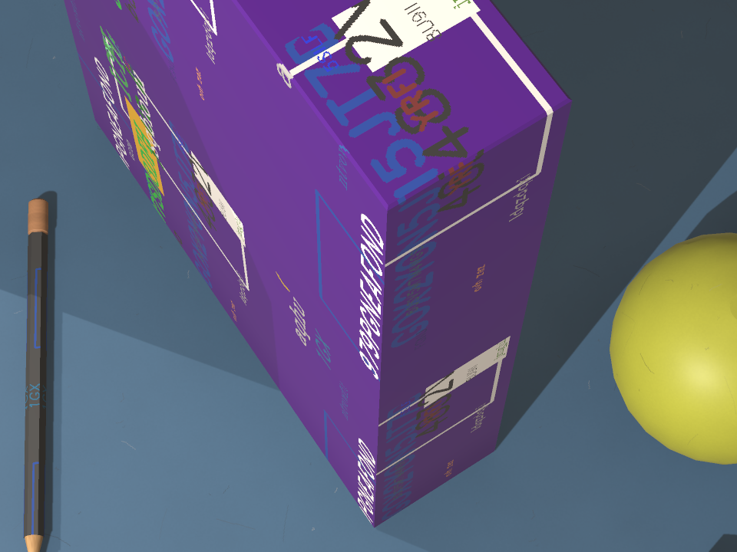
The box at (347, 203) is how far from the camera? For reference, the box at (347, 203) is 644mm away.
644mm
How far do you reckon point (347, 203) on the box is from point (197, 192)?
Roughly 244mm
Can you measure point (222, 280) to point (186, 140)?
Roughly 129mm
